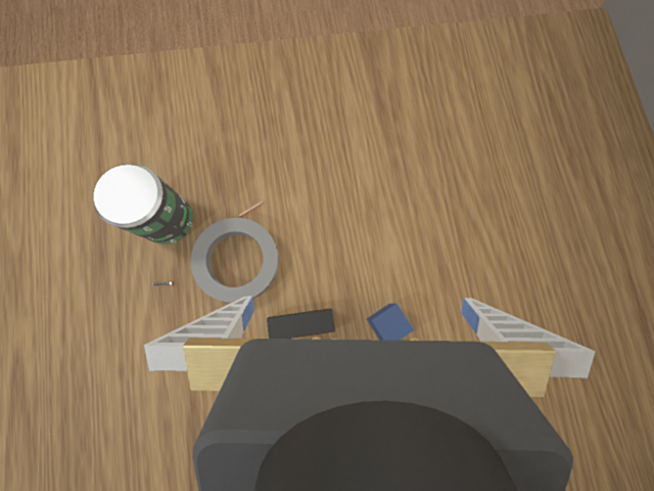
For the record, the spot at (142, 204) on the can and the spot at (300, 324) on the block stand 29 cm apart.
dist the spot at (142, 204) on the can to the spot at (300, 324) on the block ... 29 cm
